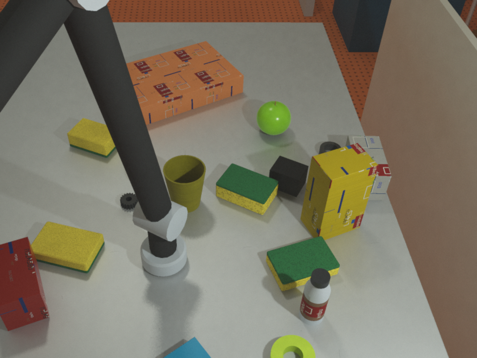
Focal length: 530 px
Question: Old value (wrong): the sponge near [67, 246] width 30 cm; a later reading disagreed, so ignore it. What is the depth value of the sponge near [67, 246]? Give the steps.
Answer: Physical size ≈ 7.9 cm
Endpoints: (62, 267), (72, 226)
Size in the image = √((72 − 62)² + (267 − 226)²) = 42 px
Depth = focal length × physical size / size in the image = 530 × 7.9 / 42 = 99.7 cm
